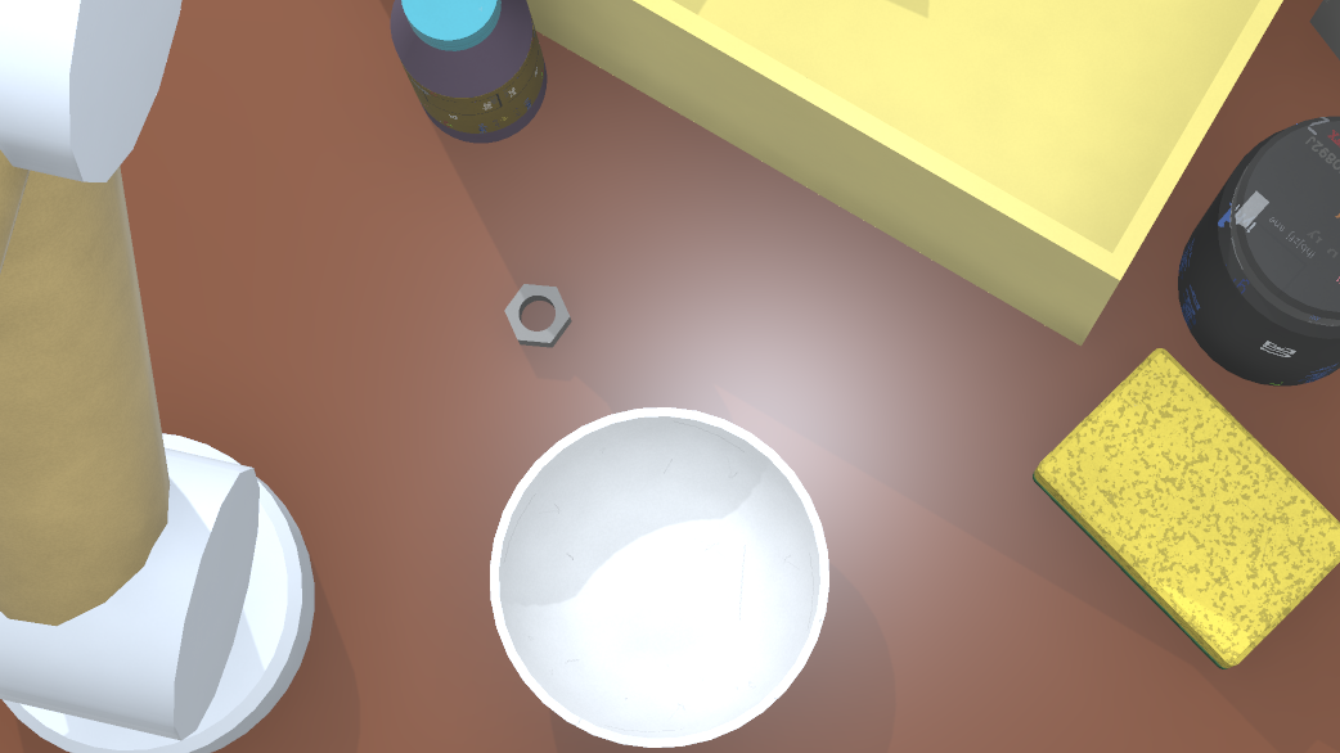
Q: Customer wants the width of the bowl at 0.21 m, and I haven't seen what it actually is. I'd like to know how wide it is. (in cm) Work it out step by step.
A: Distance from the camera ≈ 98.9 cm
Edge pixels: (490, 577), (828, 577)
Size in pixels = 828 − 490 = 338 px
Focal length ≈ 3060 px
Actual size = distance from the camera × size in pixels / focal length = 98.9 × 338 / 3060 = 10.9 cm
